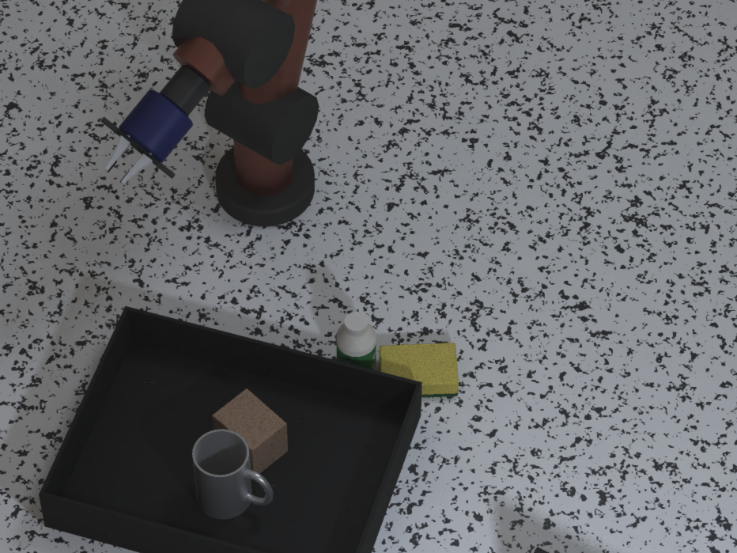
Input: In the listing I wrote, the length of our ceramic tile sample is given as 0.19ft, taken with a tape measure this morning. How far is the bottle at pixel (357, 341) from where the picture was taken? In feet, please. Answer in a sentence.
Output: The camera is 11ft from the bottle at pixel (357, 341).
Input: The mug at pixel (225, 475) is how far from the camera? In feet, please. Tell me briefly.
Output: Approximately 10ft.
